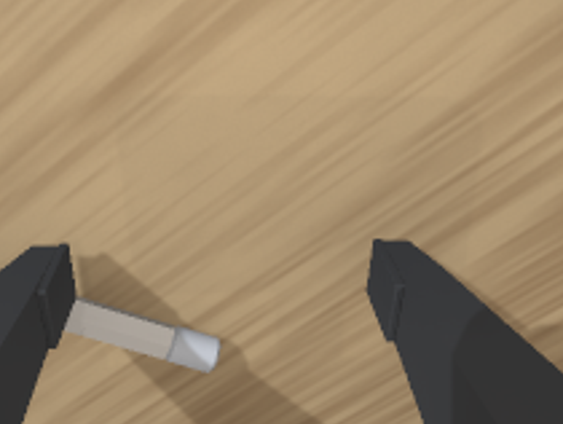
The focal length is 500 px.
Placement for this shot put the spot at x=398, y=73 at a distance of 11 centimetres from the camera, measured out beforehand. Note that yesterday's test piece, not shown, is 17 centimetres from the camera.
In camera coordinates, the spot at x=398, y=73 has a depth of 11 centimetres.
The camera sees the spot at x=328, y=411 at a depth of 16 centimetres.
